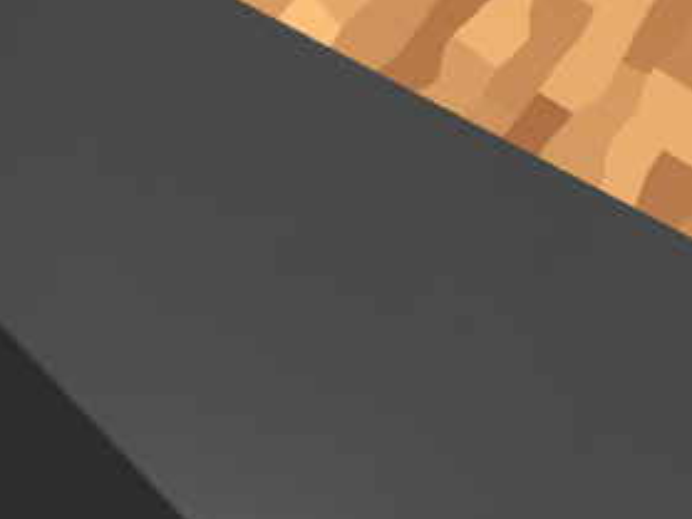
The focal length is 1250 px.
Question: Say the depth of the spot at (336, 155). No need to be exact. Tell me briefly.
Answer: Roughly 25 centimetres.

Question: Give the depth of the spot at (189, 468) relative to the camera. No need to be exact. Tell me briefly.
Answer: Roughly 22 centimetres from the viewpoint.

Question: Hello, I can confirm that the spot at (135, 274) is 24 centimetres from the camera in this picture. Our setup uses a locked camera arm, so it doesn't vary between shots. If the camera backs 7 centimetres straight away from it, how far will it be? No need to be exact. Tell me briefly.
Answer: It works out to 31 centimetres.

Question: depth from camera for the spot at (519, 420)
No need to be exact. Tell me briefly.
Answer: That's 23 centimetres.

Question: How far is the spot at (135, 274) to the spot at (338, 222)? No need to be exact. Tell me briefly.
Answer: It comes to 4 centimetres.

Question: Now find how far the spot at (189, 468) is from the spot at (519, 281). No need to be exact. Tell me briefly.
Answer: It comes to 7 centimetres.

